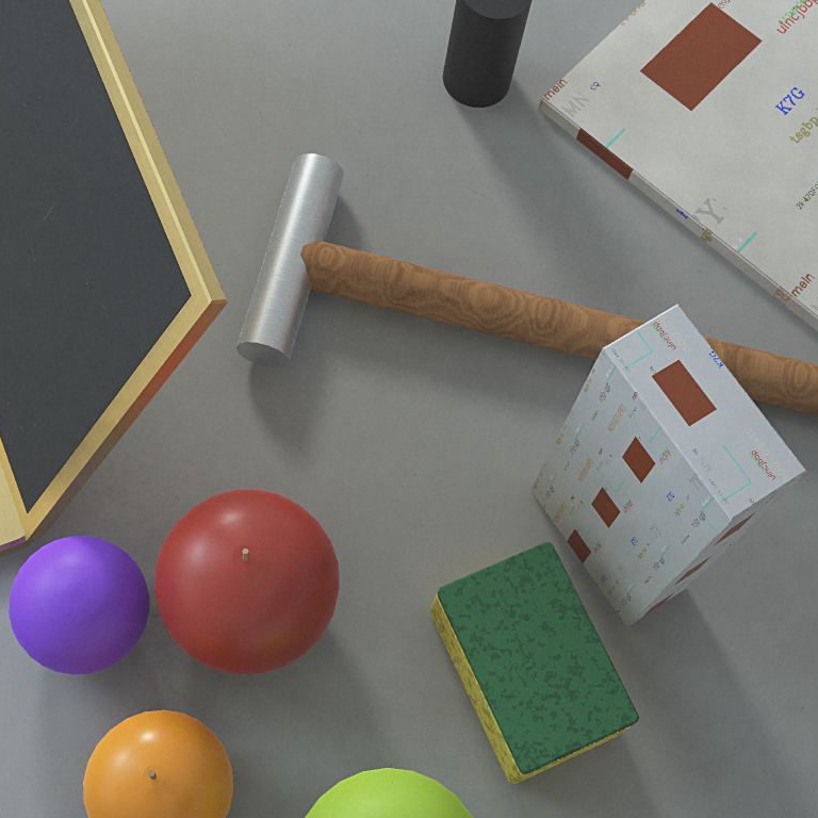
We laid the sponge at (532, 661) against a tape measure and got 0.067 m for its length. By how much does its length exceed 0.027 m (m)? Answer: 0.04 m
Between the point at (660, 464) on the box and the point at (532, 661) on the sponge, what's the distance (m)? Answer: 0.094 m
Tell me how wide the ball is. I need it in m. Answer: 0.044 m
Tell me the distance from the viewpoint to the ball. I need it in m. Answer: 0.45 m
